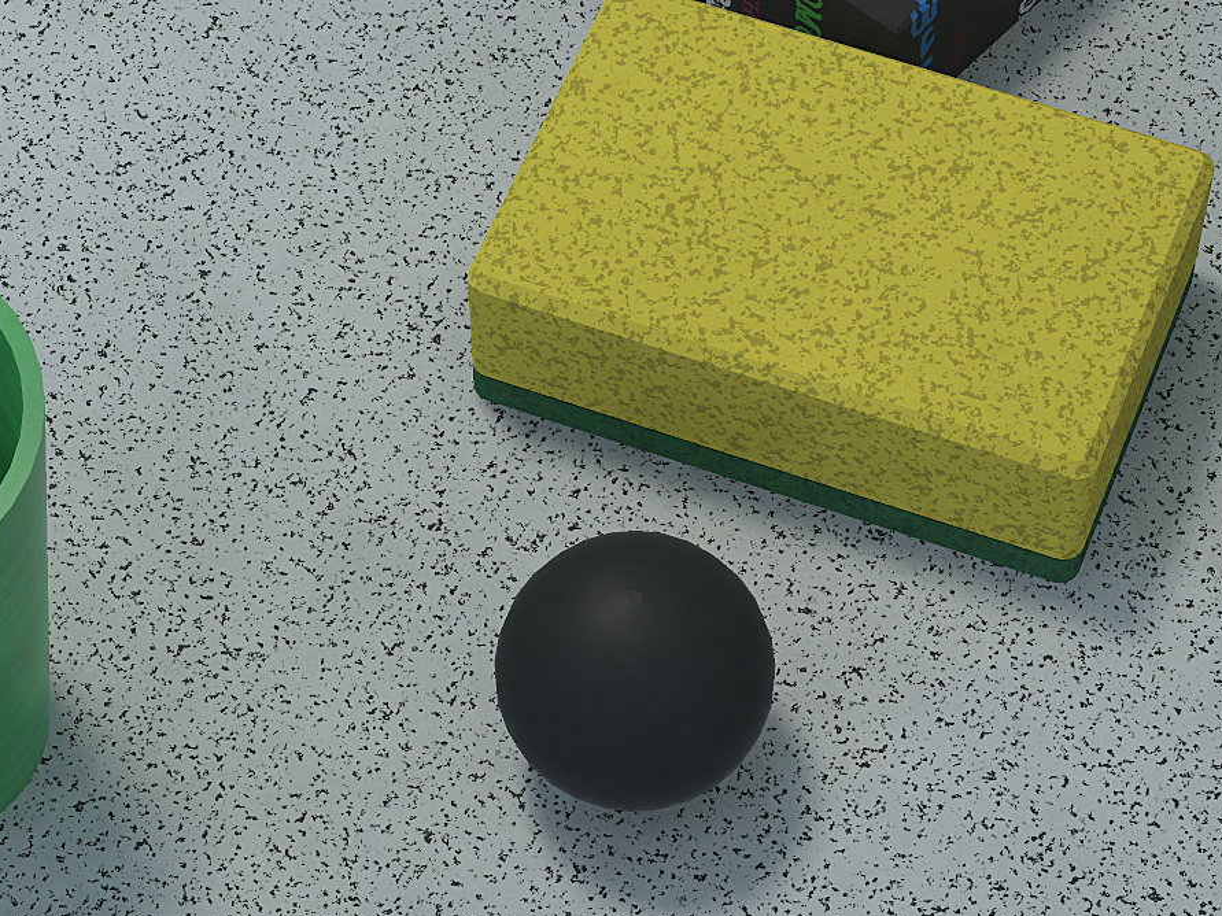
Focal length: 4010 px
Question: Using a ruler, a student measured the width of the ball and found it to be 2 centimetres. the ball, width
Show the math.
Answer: Physical size ≈ 2.0 cm (given)
Answer: 2.0 cm
